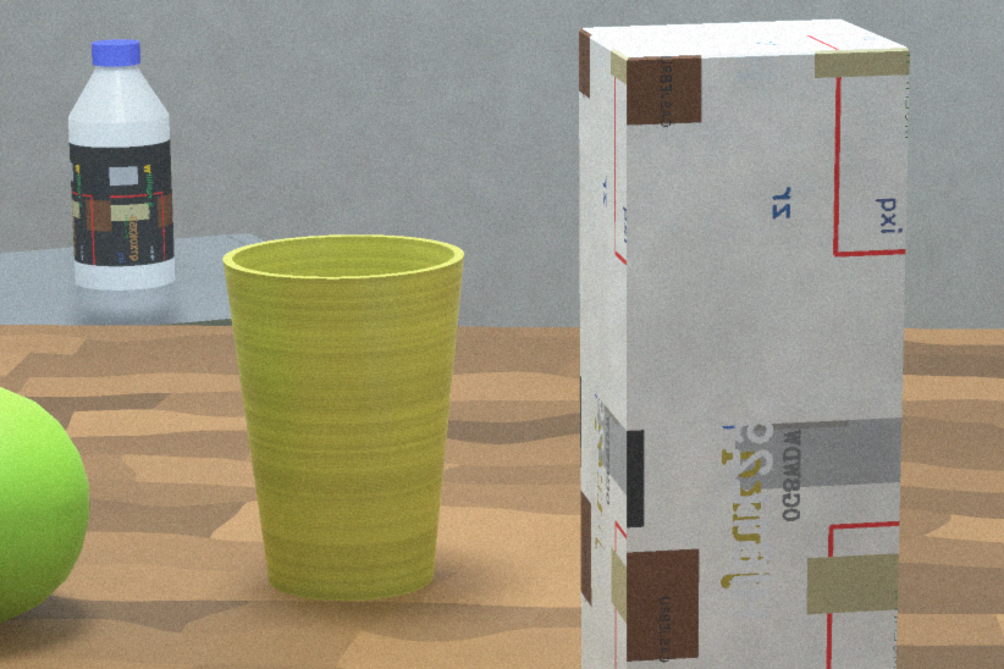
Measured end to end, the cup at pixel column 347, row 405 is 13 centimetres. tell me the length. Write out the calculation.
Actual size = 13.0 cm (your figure)
No estimate is needed, so the answer is 13.0 cm.
